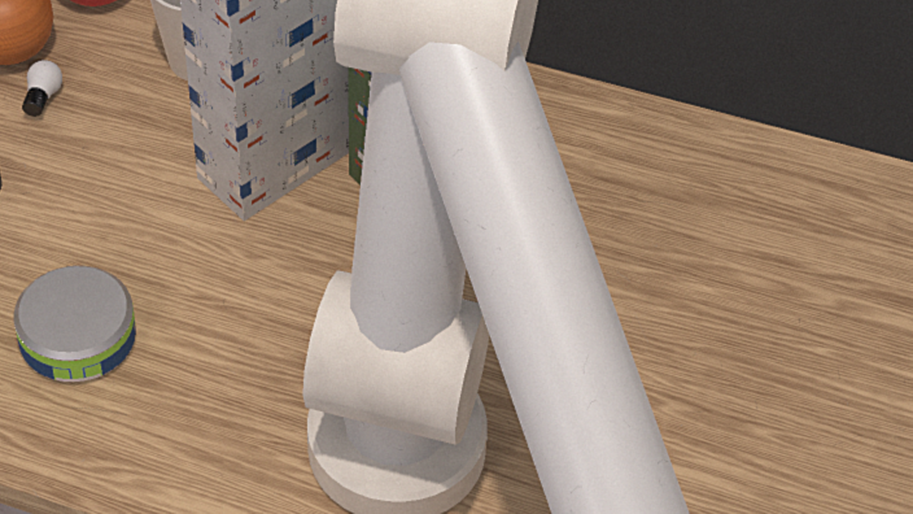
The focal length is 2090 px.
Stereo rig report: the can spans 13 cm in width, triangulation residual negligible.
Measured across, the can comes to 13 cm.
